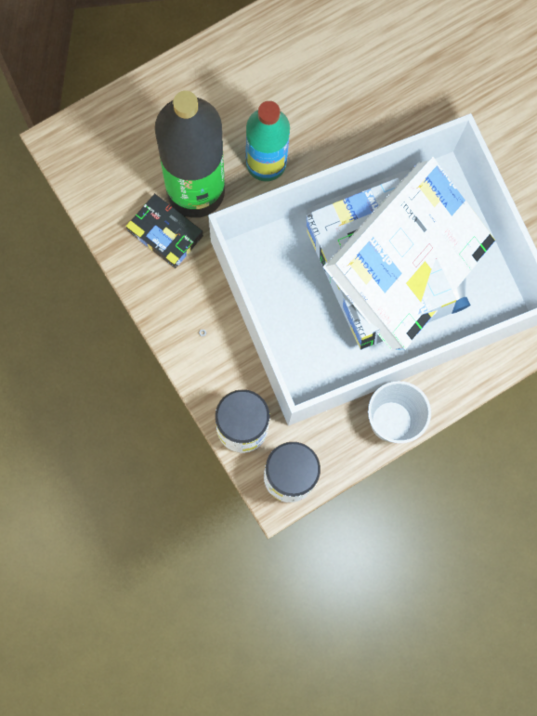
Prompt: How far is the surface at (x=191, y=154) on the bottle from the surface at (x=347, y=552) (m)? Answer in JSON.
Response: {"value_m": 1.18}

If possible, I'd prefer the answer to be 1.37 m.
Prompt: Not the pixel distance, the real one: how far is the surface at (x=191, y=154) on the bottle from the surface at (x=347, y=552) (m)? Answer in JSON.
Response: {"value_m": 1.18}

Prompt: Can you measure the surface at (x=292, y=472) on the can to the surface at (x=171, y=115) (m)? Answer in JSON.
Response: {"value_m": 0.49}

